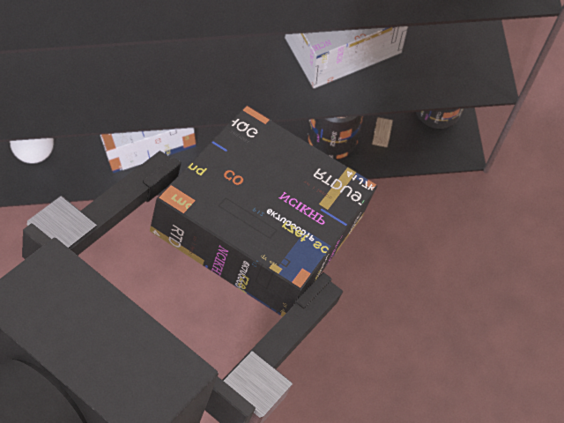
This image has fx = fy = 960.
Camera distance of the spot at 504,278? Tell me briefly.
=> I'd say 127.3 centimeters.
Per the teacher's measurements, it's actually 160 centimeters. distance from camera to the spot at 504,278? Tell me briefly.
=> The answer is 160 centimeters.
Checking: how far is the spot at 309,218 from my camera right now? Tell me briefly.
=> Depth: 56.8 centimeters.
